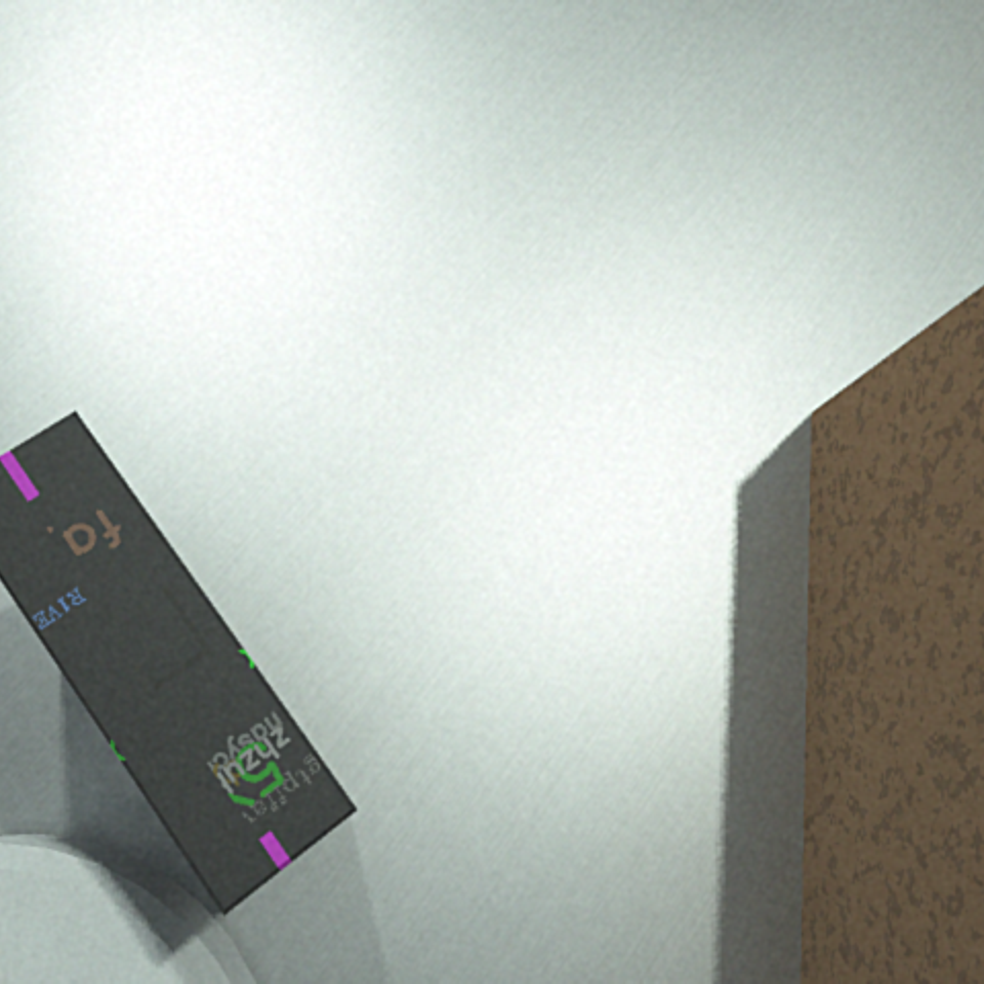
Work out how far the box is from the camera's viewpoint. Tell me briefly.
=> Somewhere near 6 inches.
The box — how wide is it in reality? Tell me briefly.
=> Just about 1 inch.
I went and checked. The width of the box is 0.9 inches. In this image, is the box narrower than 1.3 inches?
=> Yep.
